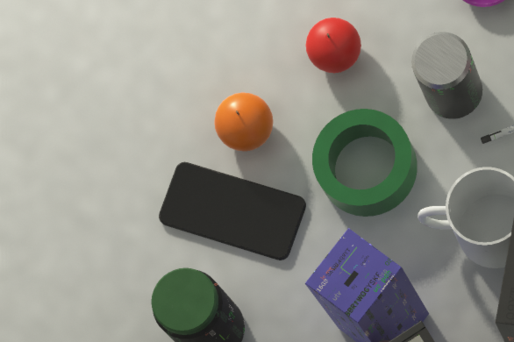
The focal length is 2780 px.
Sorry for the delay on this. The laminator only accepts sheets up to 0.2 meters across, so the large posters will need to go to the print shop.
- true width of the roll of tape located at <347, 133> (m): 0.11
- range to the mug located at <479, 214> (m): 3.12
